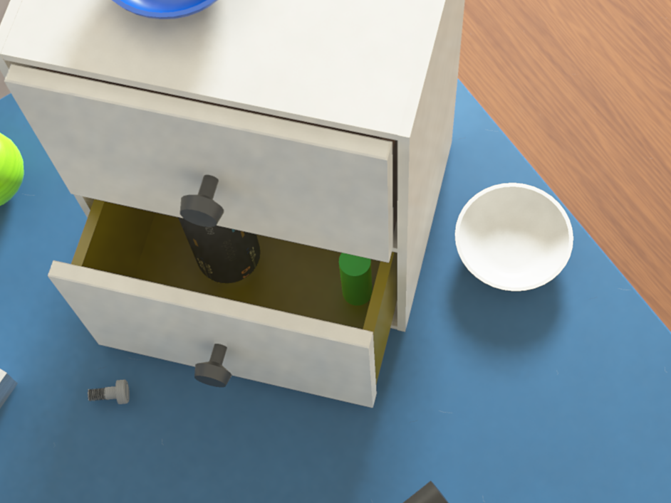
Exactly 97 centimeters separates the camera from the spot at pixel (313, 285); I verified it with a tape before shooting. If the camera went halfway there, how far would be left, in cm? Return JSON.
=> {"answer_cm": 48.5}
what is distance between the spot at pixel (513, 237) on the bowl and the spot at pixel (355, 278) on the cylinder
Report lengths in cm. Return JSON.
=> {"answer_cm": 15.8}
